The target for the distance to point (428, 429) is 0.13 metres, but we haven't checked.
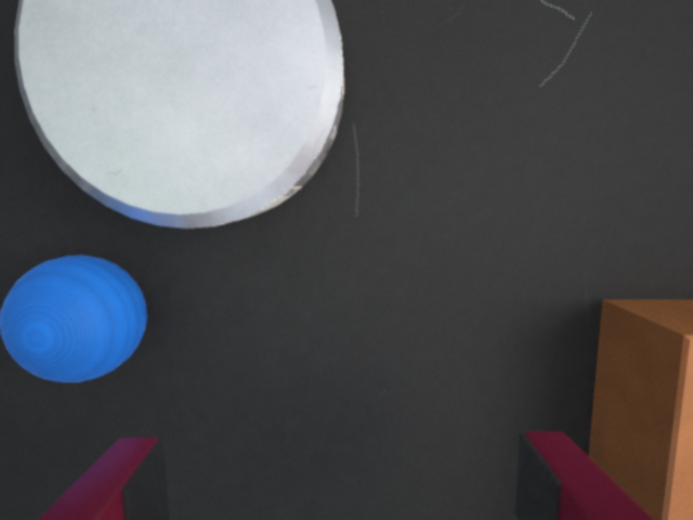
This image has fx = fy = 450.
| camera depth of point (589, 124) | 0.15 metres |
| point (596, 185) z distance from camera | 0.15 metres |
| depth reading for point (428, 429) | 0.17 metres |
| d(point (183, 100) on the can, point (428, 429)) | 0.14 metres |
